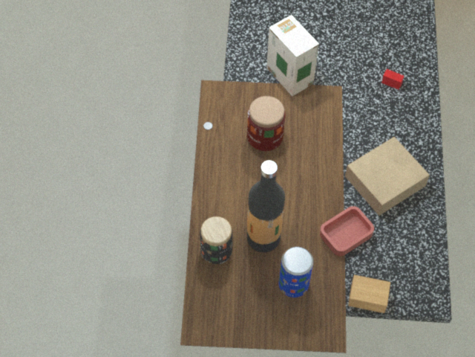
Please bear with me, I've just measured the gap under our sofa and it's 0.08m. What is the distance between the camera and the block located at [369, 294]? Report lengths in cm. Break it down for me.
Physical size ≈ 8.0 cm
Opposite edges: (350, 290), (387, 297)
Apparent size = √((387 − 350)² + (297 − 290)²) = 38 px
Focal length ≈ 930 px
Distance from the camera = focal length × physical size ÷ apparent size = 930 × 8.0 ÷ 38 = 195.8 cm
